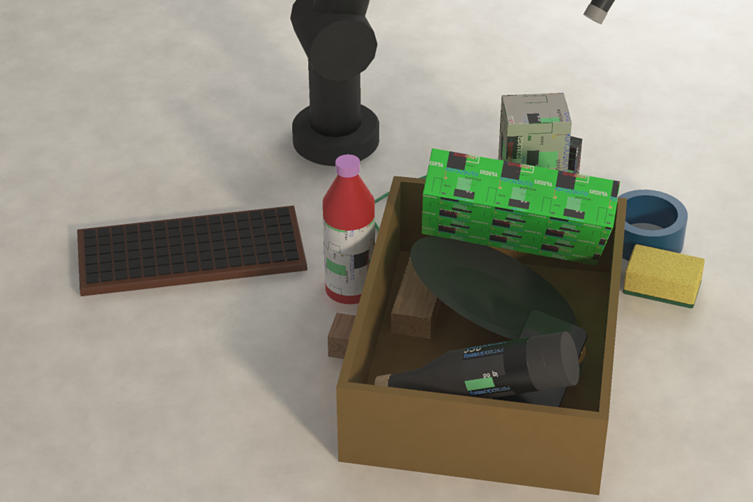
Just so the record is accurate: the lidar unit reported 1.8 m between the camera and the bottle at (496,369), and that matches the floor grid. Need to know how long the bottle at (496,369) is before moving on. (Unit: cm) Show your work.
Distance from the camera = 180.0 cm (from the question)
Edge pixels: (394, 387), (577, 357)
Apparent size = √((577 − 394)² + (387 − 357)²) = 185 px
Focal length ≈ 1590 px
Real size = distance from the camera × apparent size / focal length = 180.0 × 185 / 1590 = 20.9 cm
